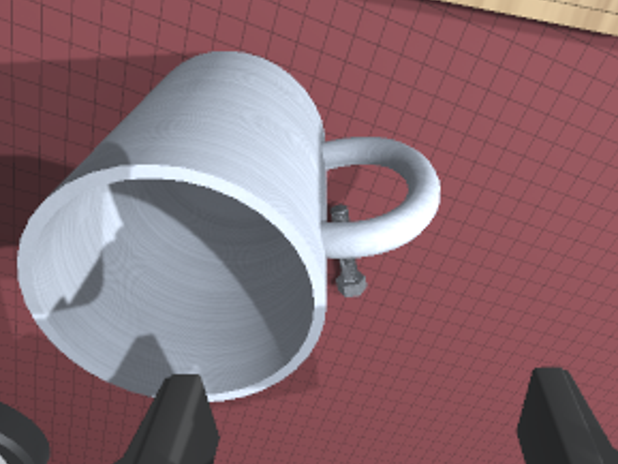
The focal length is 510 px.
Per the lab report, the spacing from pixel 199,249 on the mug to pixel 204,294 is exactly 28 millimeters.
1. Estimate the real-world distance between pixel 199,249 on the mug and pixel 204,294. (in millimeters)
28 millimeters.
